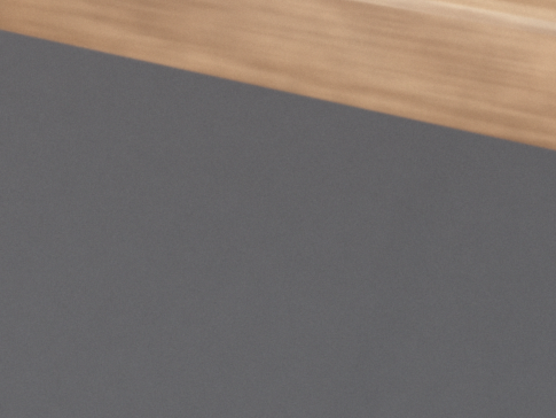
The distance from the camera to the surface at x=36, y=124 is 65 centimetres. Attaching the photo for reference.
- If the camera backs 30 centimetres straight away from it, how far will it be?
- 95 centimetres
